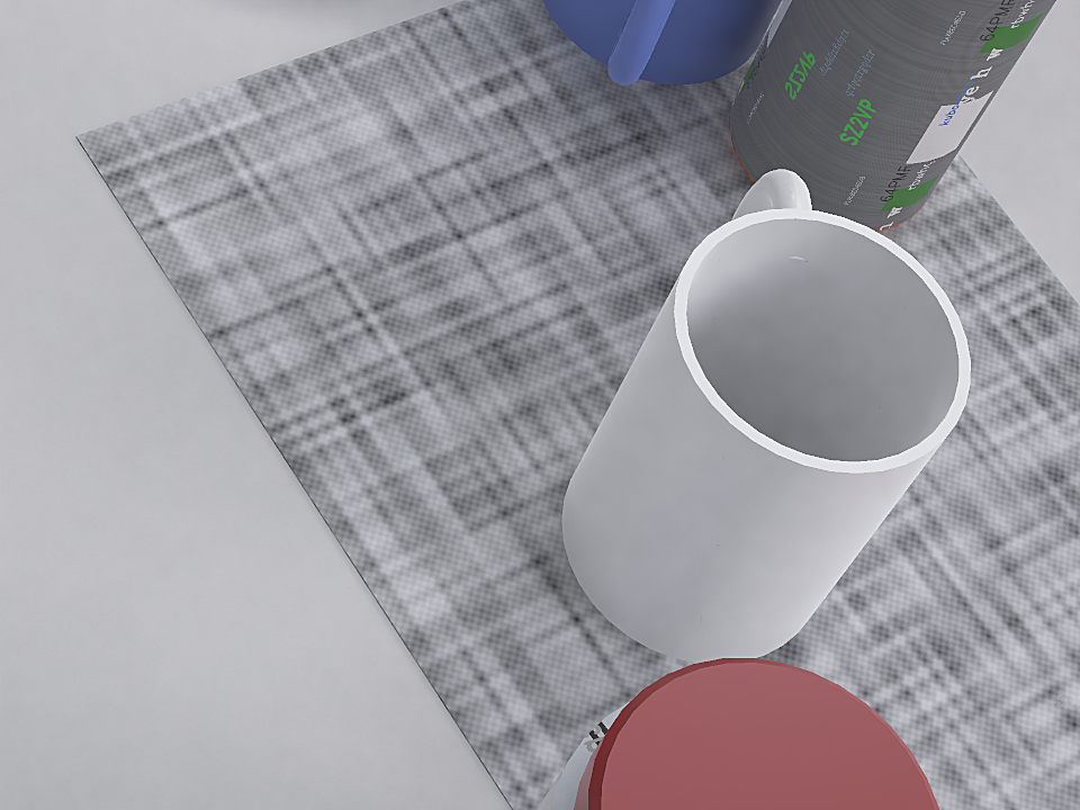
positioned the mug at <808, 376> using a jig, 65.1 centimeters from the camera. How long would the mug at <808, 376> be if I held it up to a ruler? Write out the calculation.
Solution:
Distance: about 65.1 cm, as given
Edge pixels: (611, 622), (895, 244)
Size in pixels = sqrt((895 - 611)^2 + (622 - 244)^2) = 473 px
Focal length: about 2570 px
Real size = distance * size in pixels / focal length = 65.1 * 473 / 2570 = 12.0 cm
